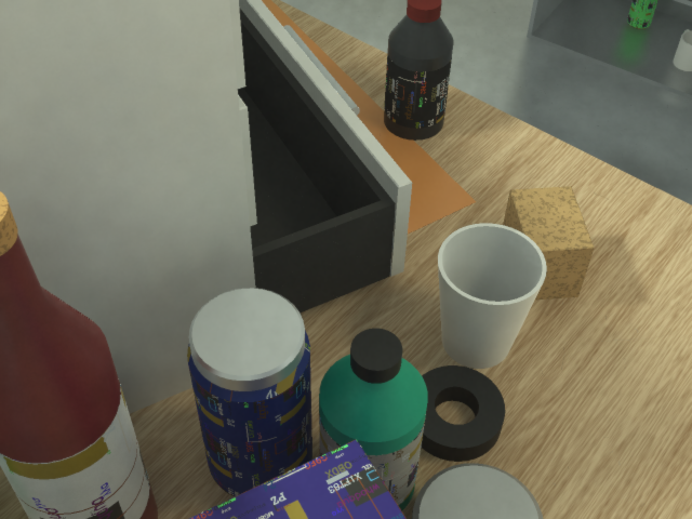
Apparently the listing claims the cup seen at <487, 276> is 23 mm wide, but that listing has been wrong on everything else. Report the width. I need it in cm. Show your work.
Depth ≈ 65.3 cm
Opposite edges: (437, 271), (525, 315)
Apparent span = √((525 − 437)² + (315 − 271)²) = 98 px
Focal length ≈ 920 px
True span = depth × apparent span ÷ focal length = 65.3 × 98 ÷ 920 = 7.0 cm
